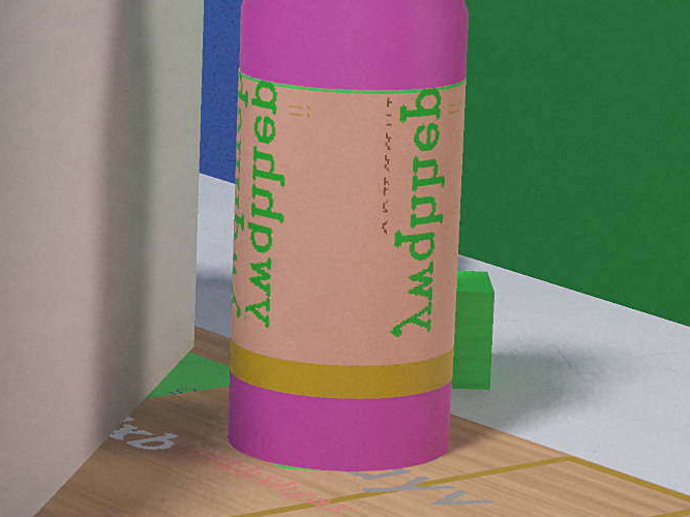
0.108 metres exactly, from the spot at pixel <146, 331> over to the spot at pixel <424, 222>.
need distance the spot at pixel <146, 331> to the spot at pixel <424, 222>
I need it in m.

0.108 metres

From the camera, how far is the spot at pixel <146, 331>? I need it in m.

0.927 metres

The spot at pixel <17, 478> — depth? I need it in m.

0.793 metres

